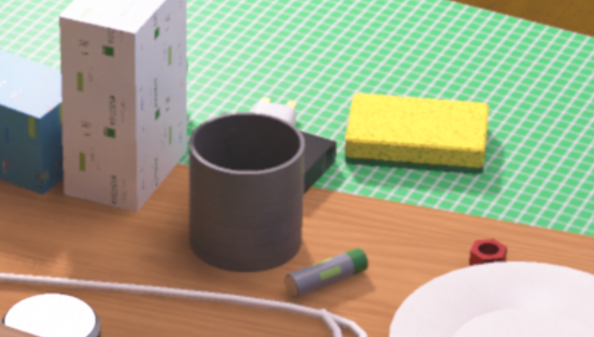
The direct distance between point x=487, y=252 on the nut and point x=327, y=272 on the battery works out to 0.13 m.
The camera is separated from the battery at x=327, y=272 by 1.98 m.
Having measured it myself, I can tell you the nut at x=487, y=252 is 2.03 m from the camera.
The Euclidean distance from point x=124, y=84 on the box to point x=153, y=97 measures 0.04 m.
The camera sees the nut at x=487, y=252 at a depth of 2.03 m.
